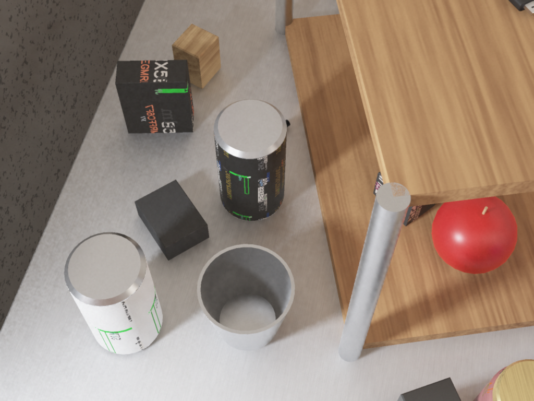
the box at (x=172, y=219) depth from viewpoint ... 73.6 centimetres
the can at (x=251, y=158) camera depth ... 66.6 centimetres
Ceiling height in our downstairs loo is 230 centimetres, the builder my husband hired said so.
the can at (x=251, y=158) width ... 6.4 centimetres
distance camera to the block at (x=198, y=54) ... 81.1 centimetres
